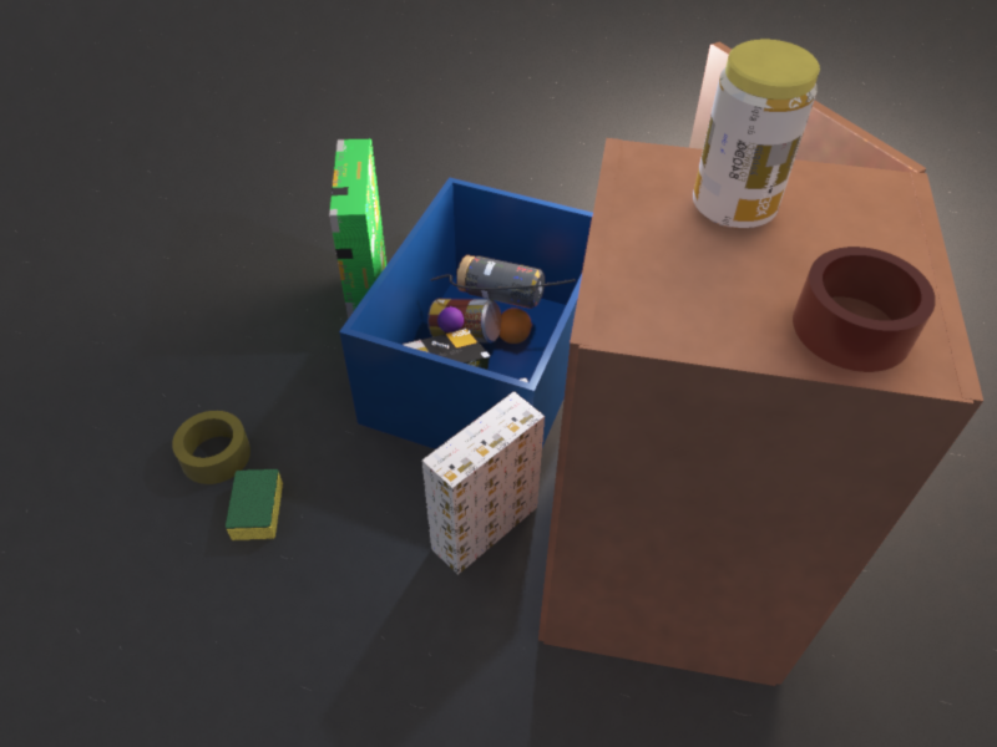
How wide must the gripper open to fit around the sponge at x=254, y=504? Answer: Roughly 0.07 m.
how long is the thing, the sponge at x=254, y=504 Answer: Roughly 0.1 m.
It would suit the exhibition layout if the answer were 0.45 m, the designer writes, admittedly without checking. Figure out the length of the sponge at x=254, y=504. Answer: Roughly 0.1 m.
